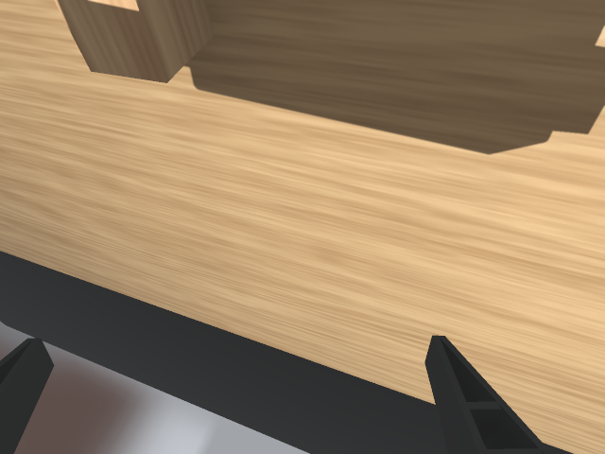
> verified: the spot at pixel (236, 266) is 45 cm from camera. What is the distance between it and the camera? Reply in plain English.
The z-distance from the camera to the spot at pixel (236, 266) is 45 cm.
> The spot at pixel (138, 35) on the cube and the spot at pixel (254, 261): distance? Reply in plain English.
The segment joining the spot at pixel (138, 35) on the cube and the spot at pixel (254, 261) has a length of 26 cm.
